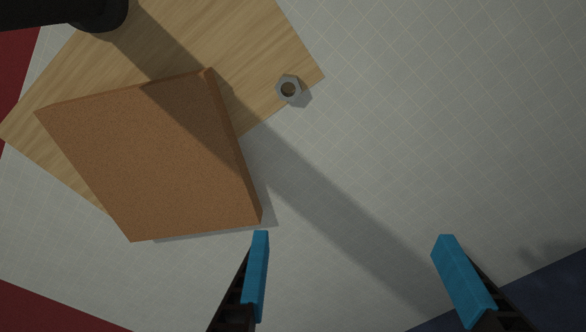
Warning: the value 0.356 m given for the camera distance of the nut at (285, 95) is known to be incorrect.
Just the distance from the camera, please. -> 0.367 m
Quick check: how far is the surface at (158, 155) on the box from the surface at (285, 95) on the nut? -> 0.207 m
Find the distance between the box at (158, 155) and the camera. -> 0.397 m
